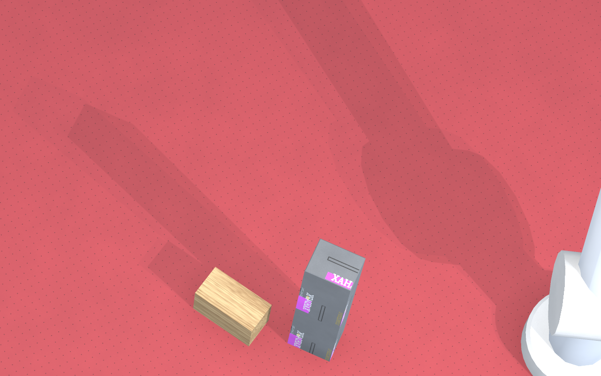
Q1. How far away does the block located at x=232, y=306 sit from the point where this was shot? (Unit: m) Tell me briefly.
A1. I'd say 2.18 meters.

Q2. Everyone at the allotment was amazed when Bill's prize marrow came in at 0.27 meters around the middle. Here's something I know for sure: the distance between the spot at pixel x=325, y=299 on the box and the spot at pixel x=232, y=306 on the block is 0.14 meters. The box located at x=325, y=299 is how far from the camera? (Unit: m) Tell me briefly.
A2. Depth: 2.01 meters.

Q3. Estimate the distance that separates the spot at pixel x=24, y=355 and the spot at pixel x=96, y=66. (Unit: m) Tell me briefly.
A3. Straight line: 0.34 meters.

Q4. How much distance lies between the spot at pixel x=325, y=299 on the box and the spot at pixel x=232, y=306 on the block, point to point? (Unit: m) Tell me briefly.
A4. I'll go with the given 0.14 meters.

